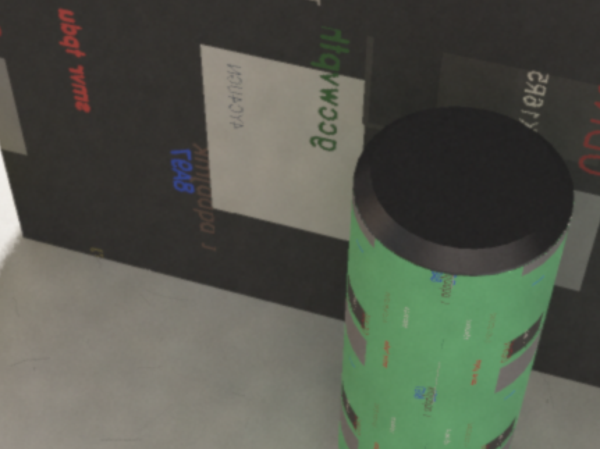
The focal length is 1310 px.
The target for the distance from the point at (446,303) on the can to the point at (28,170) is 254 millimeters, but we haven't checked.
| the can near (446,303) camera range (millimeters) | 311 |
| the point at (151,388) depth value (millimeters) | 433 |
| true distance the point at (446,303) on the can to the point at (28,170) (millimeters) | 183 |
